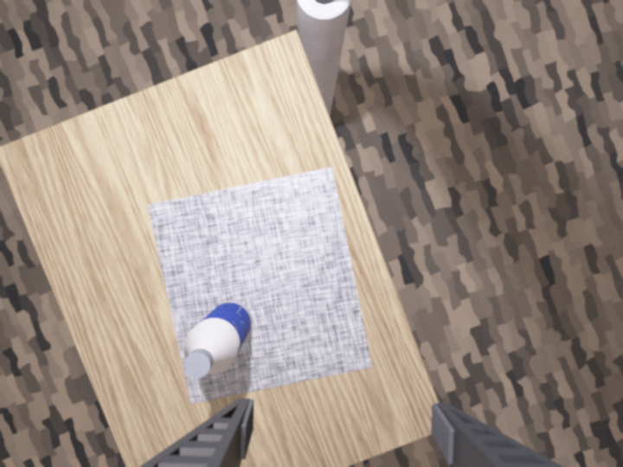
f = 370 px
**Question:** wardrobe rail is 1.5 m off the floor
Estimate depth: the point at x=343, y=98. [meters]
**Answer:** around 1.34 m

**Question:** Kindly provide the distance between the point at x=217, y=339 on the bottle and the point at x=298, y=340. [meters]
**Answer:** around 0.19 m

